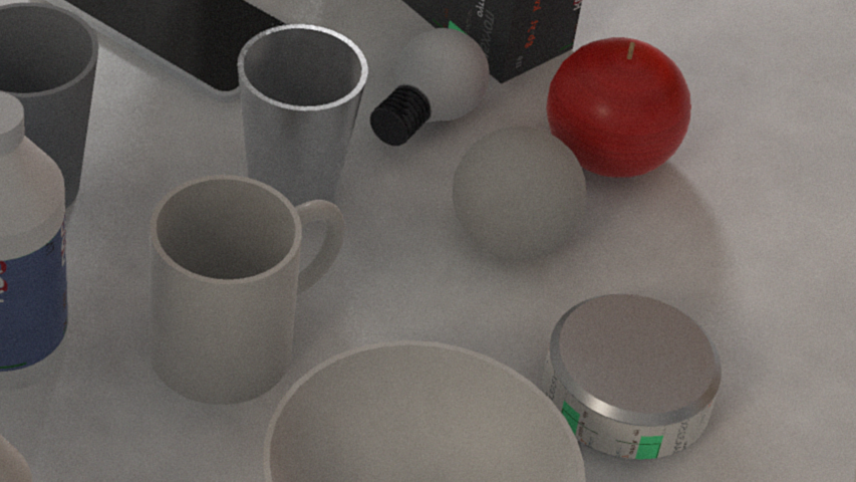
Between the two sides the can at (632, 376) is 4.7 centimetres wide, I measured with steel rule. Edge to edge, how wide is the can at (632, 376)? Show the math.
Real span = 4.7 cm (your figure)
No estimate is needed, so the answer is 4.7 cm.
